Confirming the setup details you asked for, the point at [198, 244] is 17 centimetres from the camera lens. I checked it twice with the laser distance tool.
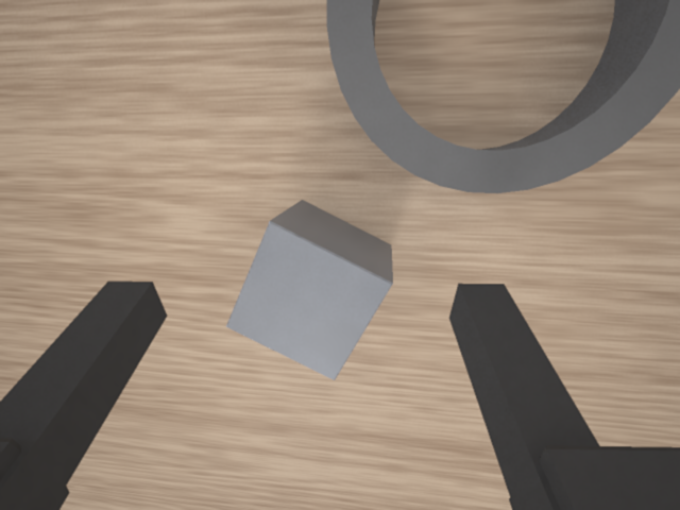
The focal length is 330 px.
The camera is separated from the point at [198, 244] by 17 centimetres.
